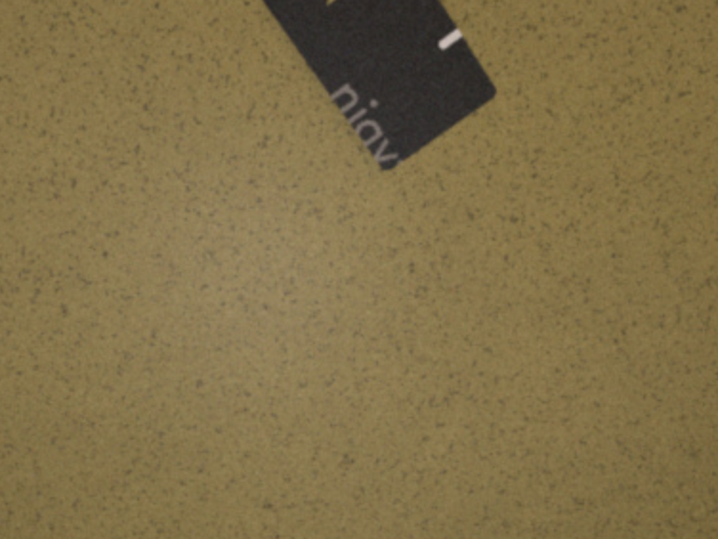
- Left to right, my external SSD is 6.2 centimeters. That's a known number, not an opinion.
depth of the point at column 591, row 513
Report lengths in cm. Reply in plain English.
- Relative to the camera, the point at column 591, row 513 sits at a depth of 40.1 centimeters.
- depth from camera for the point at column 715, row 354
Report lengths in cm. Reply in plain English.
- Relative to the camera, the point at column 715, row 354 sits at a depth of 37.7 centimeters.
